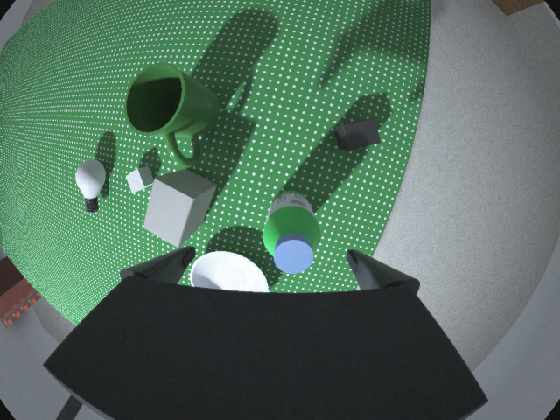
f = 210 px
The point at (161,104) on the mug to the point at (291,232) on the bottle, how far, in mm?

roughly 210 mm

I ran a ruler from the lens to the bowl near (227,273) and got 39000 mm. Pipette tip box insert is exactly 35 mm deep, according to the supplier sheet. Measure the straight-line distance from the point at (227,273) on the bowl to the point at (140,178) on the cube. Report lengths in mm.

roughly 185 mm

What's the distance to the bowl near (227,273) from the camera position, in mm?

That 39000 mm doesn't fit this picture. I'd estimate 298 mm.

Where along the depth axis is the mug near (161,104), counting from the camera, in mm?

roughly 200 mm

